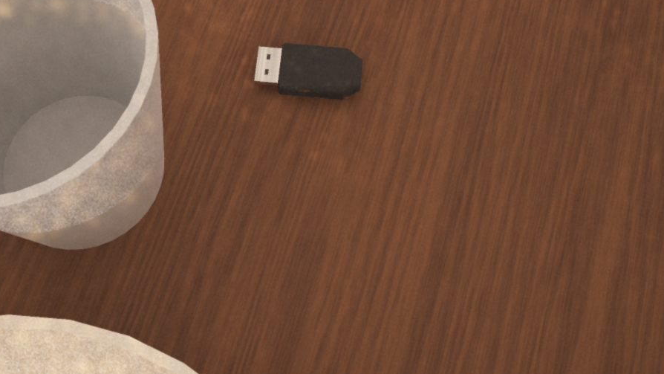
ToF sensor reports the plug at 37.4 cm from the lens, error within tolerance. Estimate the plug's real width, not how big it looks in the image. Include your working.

Depth ≈ 37.4 cm (from the question)
Edge pixels: (306, 96), (310, 44)
Span in the image = √((310 − 306)² + (96 − 44)²) = 52 px
Focal length ≈ 830 px
True span = depth × span in the image ÷ focal length = 37.4 × 52 ÷ 830 = 2.3 cm
